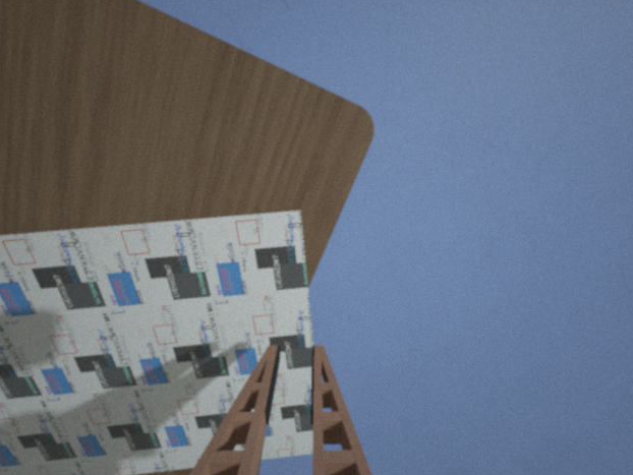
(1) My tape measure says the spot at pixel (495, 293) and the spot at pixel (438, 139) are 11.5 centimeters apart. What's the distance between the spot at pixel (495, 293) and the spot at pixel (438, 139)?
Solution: 11.5 centimeters
